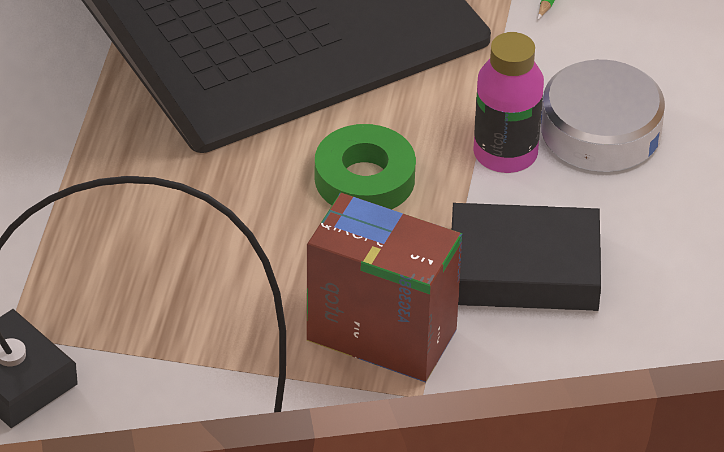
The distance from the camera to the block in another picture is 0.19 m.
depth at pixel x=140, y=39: 2.1 m.
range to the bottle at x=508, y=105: 2 m.
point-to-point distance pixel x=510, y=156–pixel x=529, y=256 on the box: 0.1 m.
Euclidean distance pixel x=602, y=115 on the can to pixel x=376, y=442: 0.6 m.
